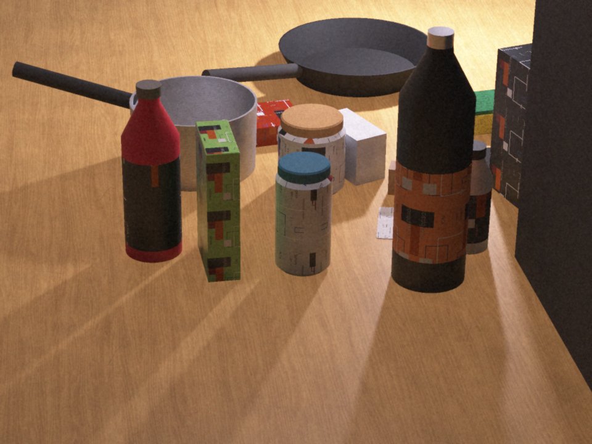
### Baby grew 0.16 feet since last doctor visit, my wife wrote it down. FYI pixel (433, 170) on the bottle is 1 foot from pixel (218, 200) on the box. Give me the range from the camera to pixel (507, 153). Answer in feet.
approx. 8.5 feet

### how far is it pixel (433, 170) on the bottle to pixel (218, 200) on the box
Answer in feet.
1 foot

